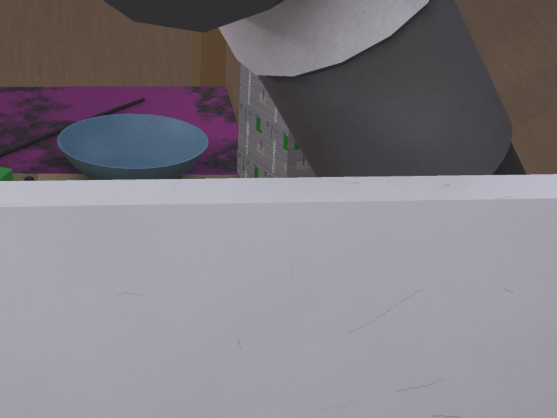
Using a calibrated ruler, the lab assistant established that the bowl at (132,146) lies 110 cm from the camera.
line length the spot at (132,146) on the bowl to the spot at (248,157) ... 11.4 cm
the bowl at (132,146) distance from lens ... 110 cm
